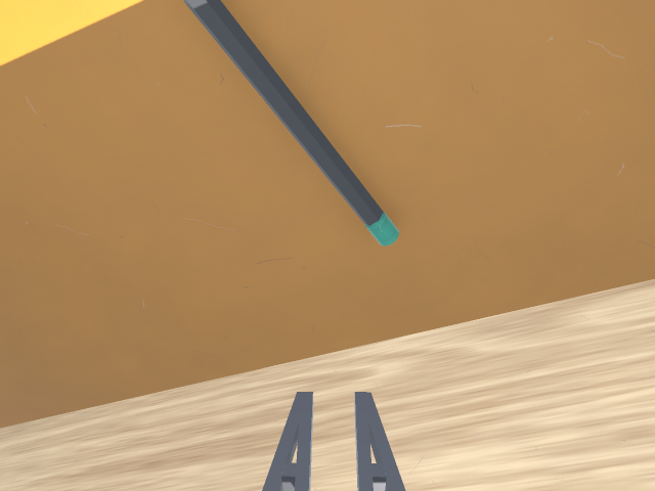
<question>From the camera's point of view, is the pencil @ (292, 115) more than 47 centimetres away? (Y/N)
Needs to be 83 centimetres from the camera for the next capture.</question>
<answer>N</answer>
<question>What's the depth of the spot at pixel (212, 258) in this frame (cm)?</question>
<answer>about 24 centimetres</answer>
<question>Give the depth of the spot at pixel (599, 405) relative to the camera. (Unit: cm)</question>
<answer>about 26 centimetres</answer>
